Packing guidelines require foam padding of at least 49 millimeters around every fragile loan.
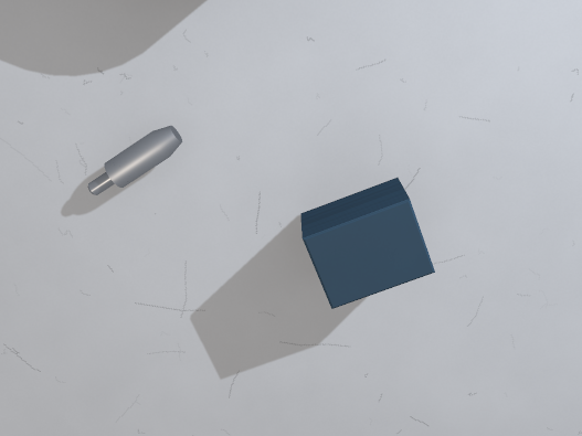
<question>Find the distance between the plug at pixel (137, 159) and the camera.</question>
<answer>About 252 millimeters</answer>
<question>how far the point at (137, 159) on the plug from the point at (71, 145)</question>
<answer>About 29 millimeters</answer>
